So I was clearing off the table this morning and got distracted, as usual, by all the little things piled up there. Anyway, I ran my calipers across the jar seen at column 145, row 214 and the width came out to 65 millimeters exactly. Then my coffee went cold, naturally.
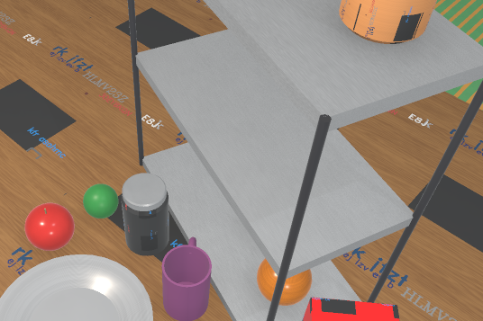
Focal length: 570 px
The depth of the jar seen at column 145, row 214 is 810 millimeters.
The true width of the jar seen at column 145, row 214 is 65 millimeters.
